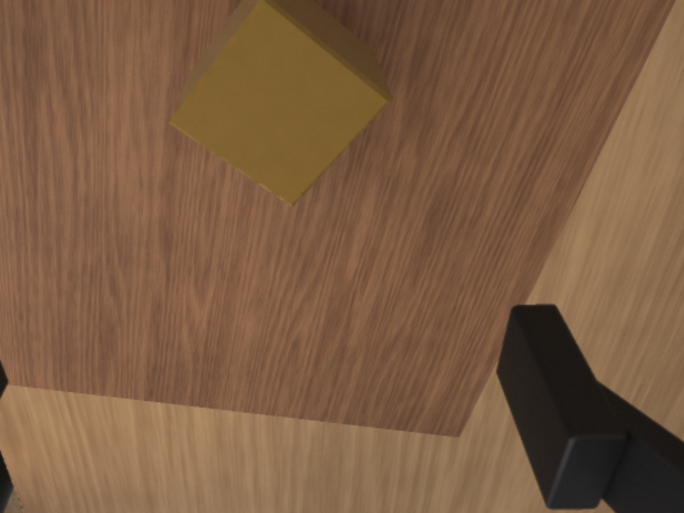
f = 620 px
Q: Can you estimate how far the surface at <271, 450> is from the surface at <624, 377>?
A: Roughly 21 centimetres.
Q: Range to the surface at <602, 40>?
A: Roughly 25 centimetres.
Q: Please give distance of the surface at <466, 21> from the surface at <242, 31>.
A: Roughly 10 centimetres.
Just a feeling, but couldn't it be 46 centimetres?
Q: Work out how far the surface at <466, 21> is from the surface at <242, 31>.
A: Roughly 10 centimetres.
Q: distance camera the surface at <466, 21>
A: Roughly 24.1 centimetres.
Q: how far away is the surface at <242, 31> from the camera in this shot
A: Roughly 18.5 centimetres.
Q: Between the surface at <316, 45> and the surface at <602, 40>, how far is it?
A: Roughly 12.9 centimetres.
